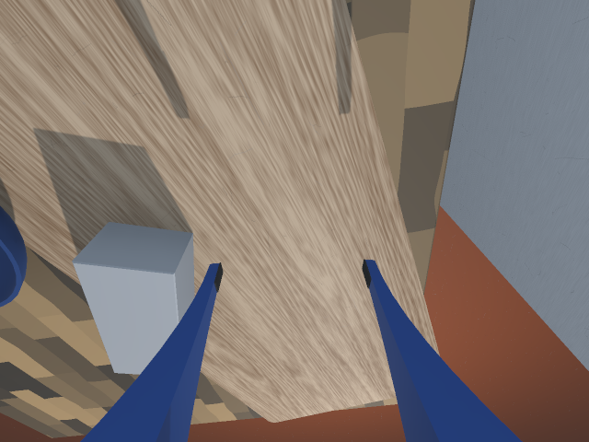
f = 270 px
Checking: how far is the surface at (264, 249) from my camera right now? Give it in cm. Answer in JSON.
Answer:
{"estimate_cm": 21.2}
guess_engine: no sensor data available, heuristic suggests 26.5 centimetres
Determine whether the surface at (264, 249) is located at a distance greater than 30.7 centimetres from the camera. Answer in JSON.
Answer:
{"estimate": false}
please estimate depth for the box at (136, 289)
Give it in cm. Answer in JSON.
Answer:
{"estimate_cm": 17.3}
